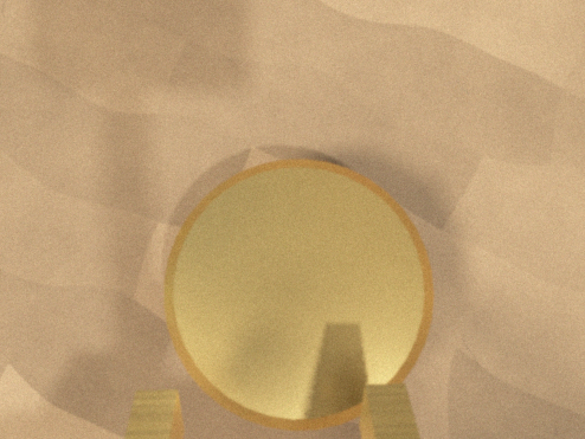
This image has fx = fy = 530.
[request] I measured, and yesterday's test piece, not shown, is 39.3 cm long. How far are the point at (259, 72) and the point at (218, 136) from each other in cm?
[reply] It comes to 3.1 cm.
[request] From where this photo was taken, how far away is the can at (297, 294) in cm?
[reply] Looks like 16.2 cm.
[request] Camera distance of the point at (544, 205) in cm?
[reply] It's roughly 20.4 cm from the lens.
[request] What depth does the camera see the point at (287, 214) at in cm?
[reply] 16.7 cm.
